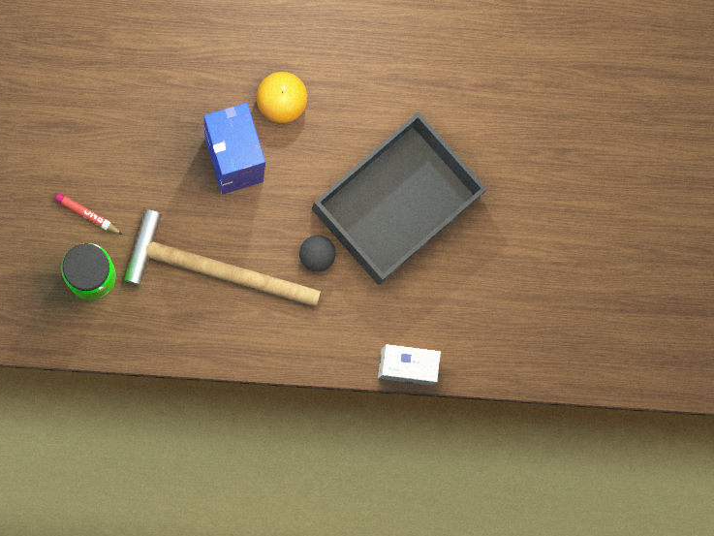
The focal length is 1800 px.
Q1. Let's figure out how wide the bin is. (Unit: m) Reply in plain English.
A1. 0.22 m

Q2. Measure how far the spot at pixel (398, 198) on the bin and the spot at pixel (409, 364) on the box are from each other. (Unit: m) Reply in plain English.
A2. The distance is about 0.27 m.

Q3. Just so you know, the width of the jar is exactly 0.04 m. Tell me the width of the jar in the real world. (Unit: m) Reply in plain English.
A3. Using the given value, 0.04 m.

